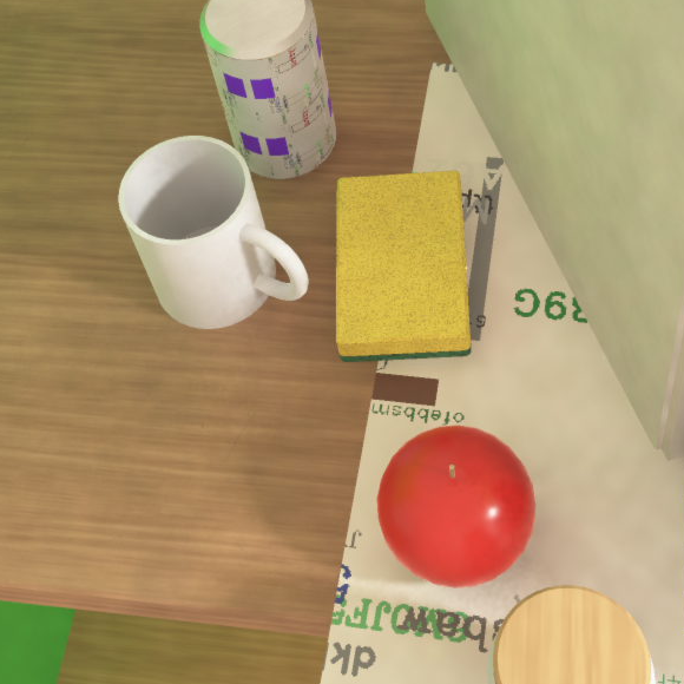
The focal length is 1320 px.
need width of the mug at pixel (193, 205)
7 centimetres.
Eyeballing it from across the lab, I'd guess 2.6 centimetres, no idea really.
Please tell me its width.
7 centimetres.
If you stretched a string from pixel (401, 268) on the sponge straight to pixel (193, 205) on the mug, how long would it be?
13.4 centimetres.
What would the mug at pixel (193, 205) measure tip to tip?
11.2 centimetres.
